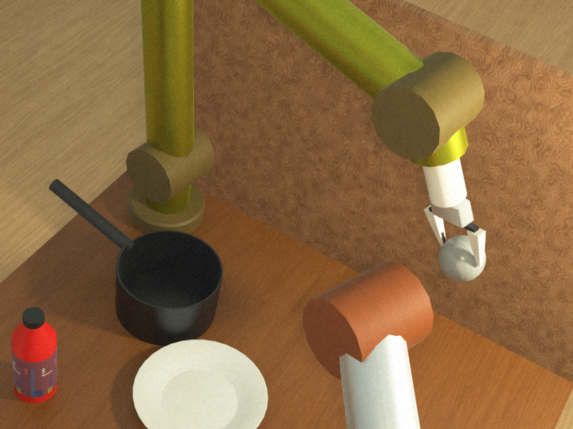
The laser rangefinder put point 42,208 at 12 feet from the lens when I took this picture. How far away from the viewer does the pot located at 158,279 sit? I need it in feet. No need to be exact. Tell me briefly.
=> It's 8 feet away.
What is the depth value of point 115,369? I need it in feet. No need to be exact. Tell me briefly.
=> Depth: 7 feet.
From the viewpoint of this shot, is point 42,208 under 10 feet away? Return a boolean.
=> False
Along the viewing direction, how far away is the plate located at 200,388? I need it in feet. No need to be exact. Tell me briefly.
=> That's 7 feet.
